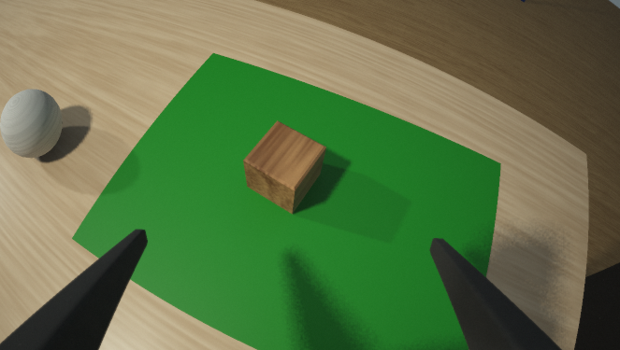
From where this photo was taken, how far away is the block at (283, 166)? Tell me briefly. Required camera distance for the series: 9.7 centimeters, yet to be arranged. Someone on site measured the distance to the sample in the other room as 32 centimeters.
Somewhere near 19.8 centimeters.
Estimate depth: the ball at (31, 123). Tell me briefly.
Maybe 18.8 centimeters.
